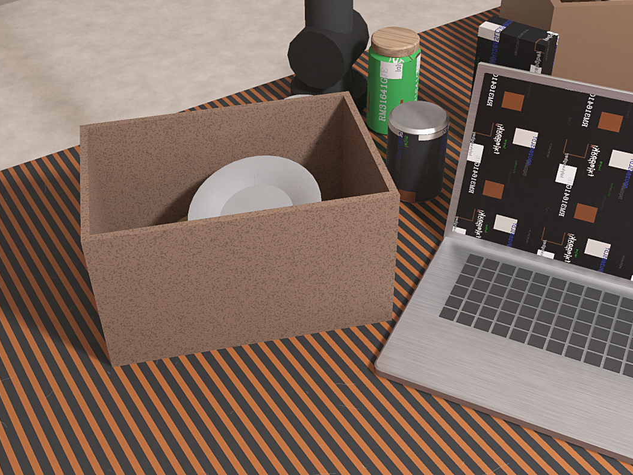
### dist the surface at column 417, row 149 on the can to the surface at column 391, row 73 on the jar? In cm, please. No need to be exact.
Approximately 16 cm.

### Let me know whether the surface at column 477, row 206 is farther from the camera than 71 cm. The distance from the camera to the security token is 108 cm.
yes

